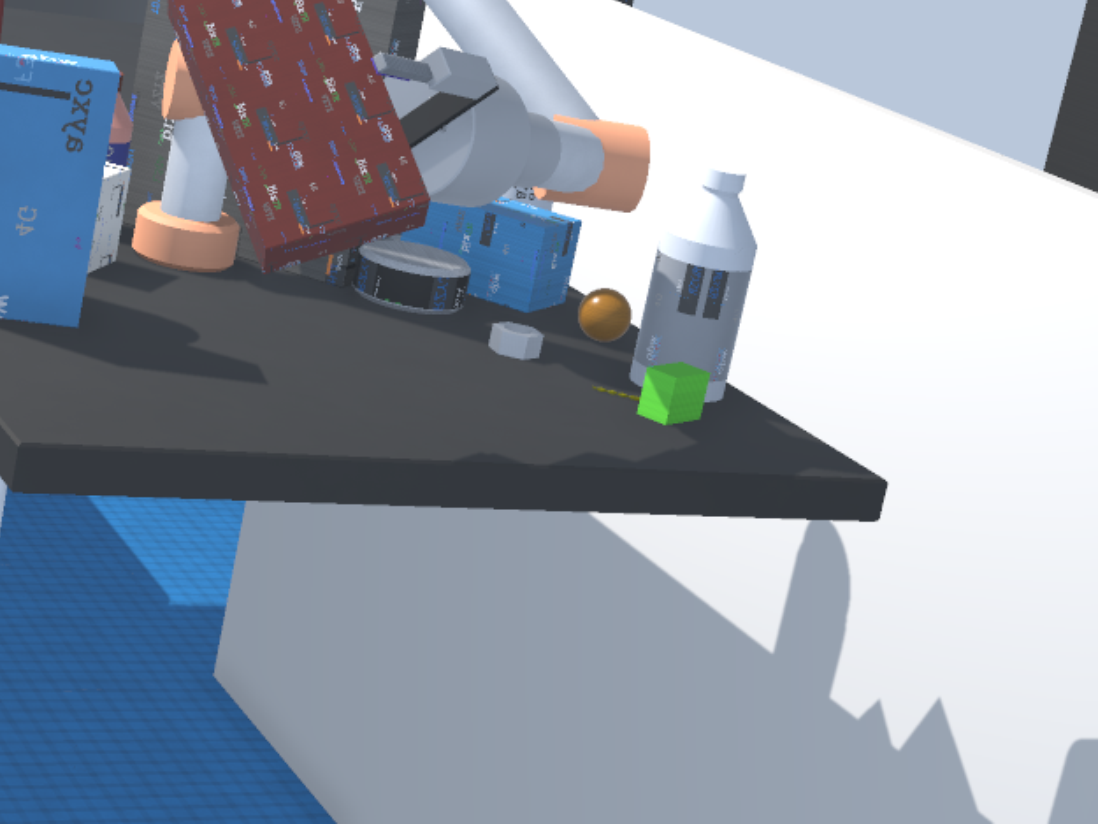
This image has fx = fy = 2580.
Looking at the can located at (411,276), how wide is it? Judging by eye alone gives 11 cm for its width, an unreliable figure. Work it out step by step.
Depth ≈ 190.0 cm
Endpoints: (355, 266), (466, 288)
Size in the image = sqrt((466 - 355)^2 + (288 - 266)^2) = 113 px
Real size = depth * size in the image / focal length = 190.0 * 113 / 2580 = 8.3 cm
